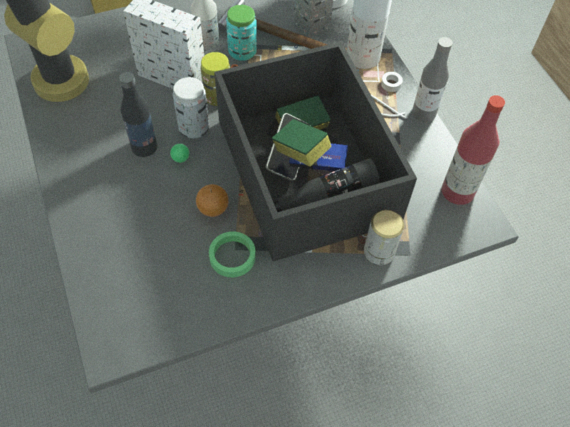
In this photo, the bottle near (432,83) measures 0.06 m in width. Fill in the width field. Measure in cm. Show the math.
Real size = 6.0 cm (from the question)
So the width is 6.0 cm.
